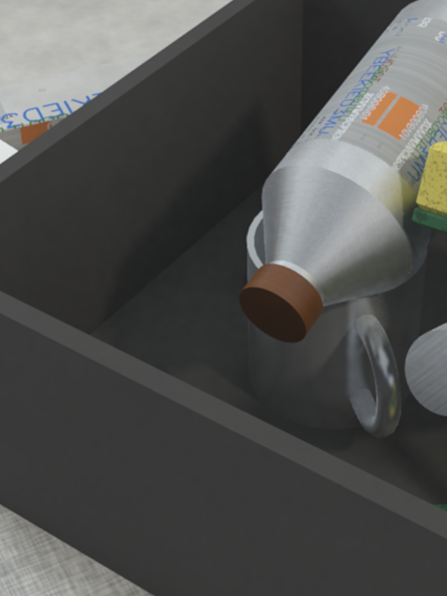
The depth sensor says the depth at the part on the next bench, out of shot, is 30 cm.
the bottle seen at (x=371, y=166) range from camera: 51.4 cm
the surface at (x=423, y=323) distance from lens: 65.5 cm
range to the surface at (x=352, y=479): 42.6 cm
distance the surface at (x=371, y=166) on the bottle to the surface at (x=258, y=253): 10.2 cm
